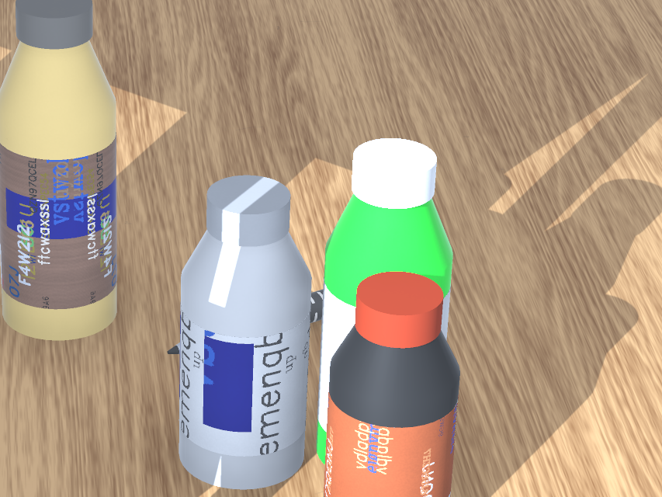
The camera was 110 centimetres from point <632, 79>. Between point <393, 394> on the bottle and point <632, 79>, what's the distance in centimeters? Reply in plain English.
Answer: It comes to 41.5 centimetres.
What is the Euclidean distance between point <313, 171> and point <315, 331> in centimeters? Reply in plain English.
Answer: I get 13.5 centimetres.
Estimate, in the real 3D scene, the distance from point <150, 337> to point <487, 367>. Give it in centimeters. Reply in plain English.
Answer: Straight line: 13 centimetres.
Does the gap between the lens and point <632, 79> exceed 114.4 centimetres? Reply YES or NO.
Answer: NO
